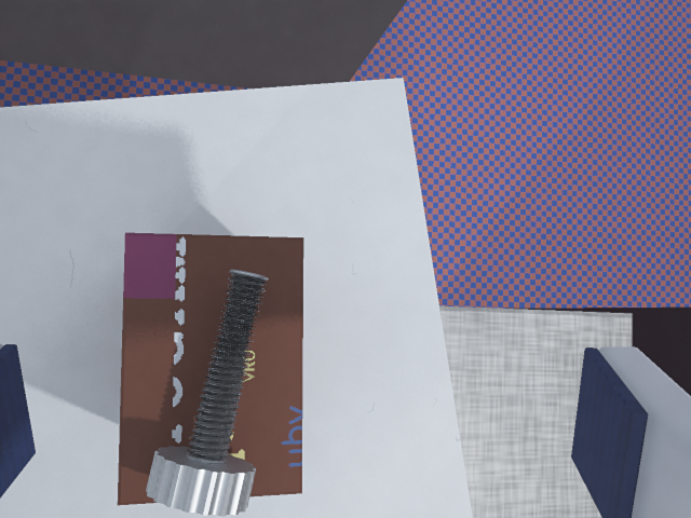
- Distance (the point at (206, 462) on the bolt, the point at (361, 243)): 147 mm
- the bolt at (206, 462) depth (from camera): 152 mm
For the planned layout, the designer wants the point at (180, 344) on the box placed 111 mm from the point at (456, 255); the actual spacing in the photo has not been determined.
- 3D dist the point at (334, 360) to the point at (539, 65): 1001 mm
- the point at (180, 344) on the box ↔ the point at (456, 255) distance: 934 mm
